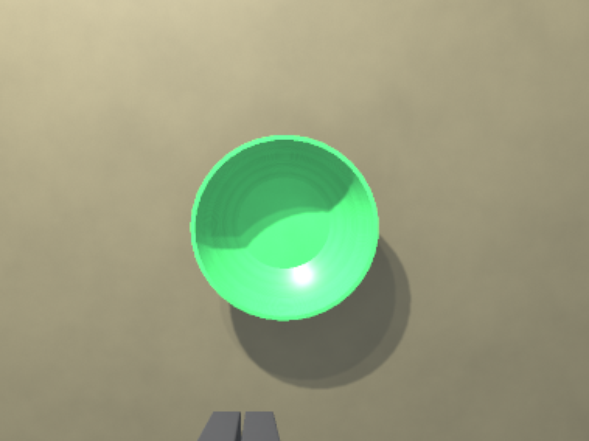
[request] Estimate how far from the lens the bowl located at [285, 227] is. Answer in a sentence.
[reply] The distance between the lens and the bowl located at [285, 227] is 36 centimetres.
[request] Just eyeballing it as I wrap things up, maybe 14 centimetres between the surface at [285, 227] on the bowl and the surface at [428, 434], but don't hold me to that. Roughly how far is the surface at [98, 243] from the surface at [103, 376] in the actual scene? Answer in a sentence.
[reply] A string stretched from the surface at [98, 243] to the surface at [103, 376] would measure 10.6 centimetres.
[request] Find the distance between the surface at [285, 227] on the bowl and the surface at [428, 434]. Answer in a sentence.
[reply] A string stretched from the surface at [285, 227] on the bowl to the surface at [428, 434] would measure 20.5 centimetres.
